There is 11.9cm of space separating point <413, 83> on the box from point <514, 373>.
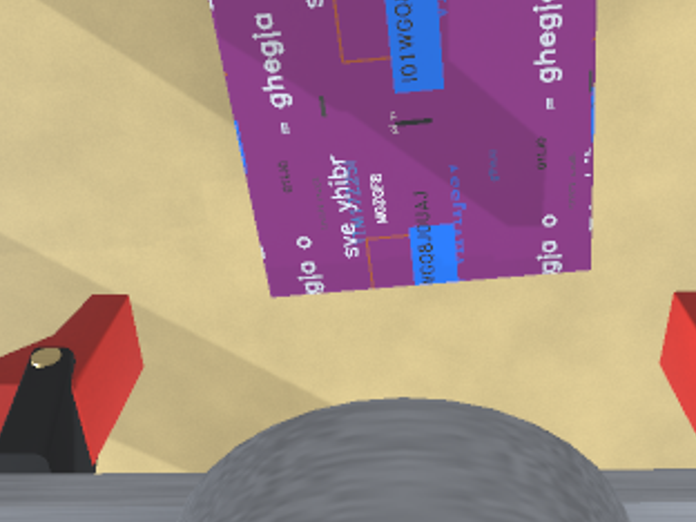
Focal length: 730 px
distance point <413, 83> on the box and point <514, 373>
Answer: Measured in 3D, the distance from point <413, 83> on the box to point <514, 373> is 11.9cm.
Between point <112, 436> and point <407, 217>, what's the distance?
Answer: Point <112, 436> and point <407, 217> are 14.4cm apart.
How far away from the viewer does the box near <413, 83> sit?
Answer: The box near <413, 83> has a depth from the camera of 10.9cm.
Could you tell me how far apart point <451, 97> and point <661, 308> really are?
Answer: In the real scene, point <451, 97> and point <661, 308> are separated by 11.4cm, point to point.
